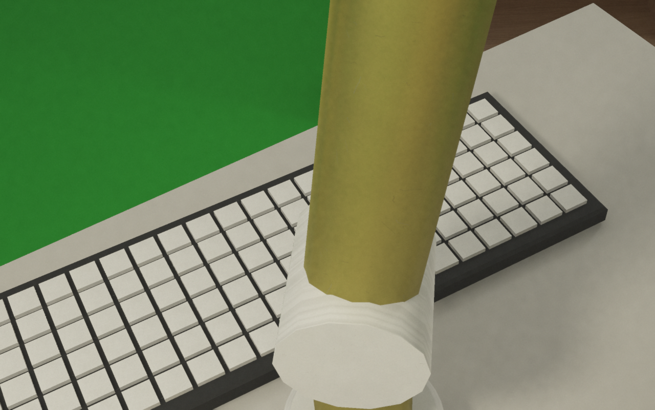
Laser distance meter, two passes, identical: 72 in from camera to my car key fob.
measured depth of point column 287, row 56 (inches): 75.4
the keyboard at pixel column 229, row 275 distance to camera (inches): 21.2
